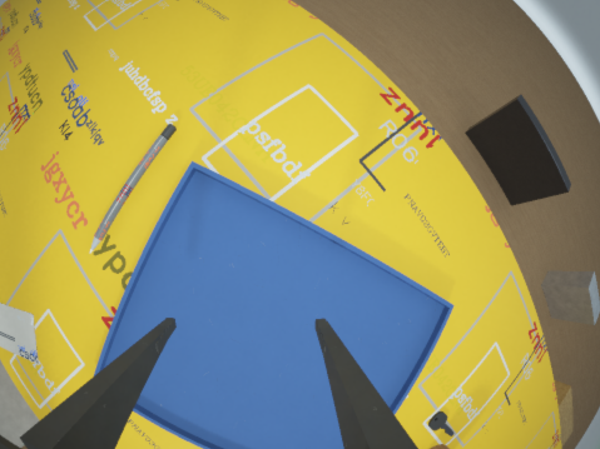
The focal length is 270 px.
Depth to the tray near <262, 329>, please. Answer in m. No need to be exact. Approx. 0.19 m
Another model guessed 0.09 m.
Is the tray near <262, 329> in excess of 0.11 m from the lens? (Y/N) Y
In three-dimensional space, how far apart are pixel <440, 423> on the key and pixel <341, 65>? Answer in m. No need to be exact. Approx. 0.37 m
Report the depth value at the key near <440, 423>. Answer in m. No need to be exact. Approx. 0.2 m
